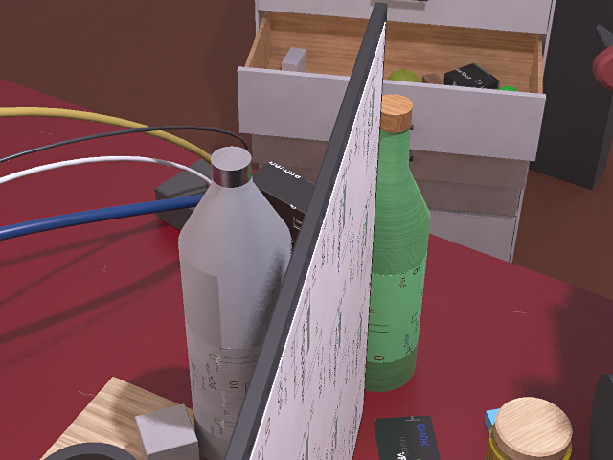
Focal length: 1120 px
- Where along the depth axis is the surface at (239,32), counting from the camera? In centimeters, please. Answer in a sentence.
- The surface at (239,32) has a depth from the camera of 334.5cm.
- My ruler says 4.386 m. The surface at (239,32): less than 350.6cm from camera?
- no
